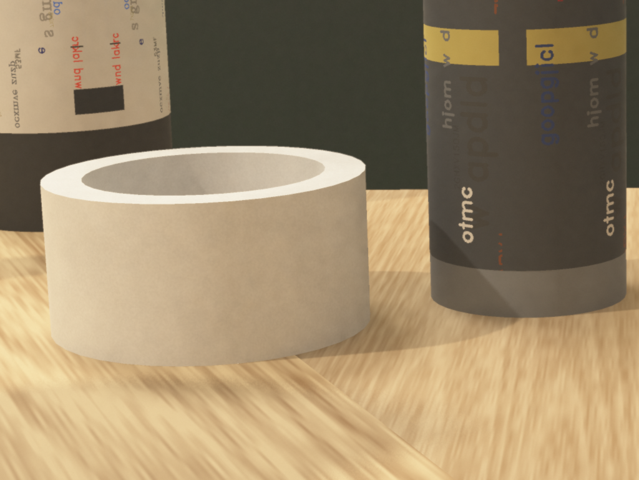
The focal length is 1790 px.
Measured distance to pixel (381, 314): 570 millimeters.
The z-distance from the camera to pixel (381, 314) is 570 millimeters.
